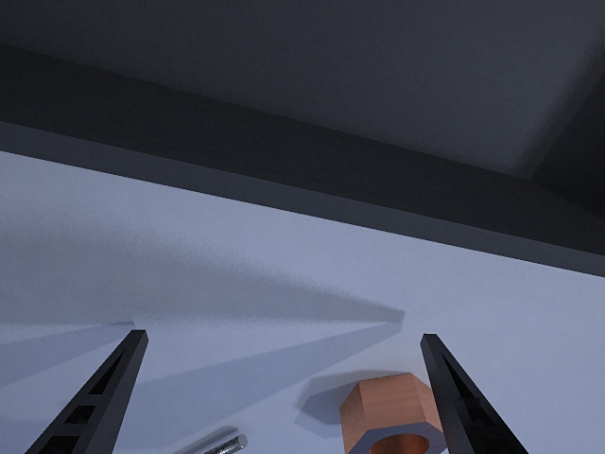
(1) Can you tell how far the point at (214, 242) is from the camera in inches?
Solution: 3.7
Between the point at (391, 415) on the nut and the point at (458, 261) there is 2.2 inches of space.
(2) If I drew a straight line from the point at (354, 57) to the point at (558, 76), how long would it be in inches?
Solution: 1.5
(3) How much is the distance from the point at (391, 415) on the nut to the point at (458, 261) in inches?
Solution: 2.2
